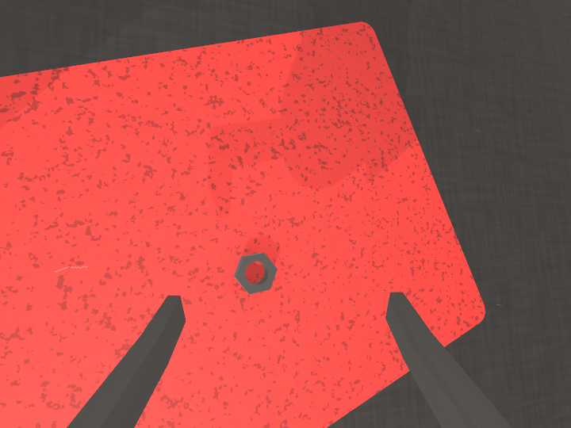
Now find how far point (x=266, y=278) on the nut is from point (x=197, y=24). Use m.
0.203 m
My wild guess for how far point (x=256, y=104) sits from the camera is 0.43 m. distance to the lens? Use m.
0.22 m
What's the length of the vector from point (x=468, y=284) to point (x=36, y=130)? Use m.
0.359 m
